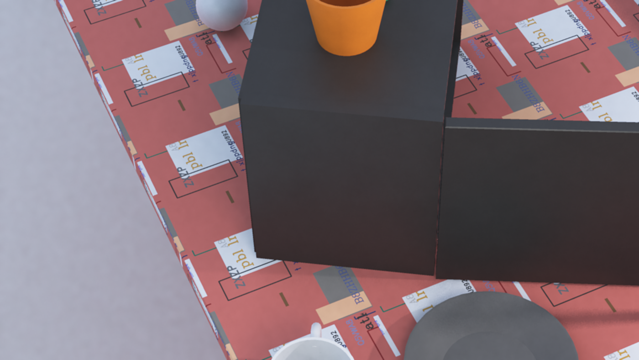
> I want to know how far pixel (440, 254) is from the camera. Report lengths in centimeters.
roughly 156 cm
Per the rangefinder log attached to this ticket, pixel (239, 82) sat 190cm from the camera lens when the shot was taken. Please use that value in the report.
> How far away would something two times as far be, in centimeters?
380 cm
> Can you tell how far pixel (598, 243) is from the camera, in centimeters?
roughly 161 cm
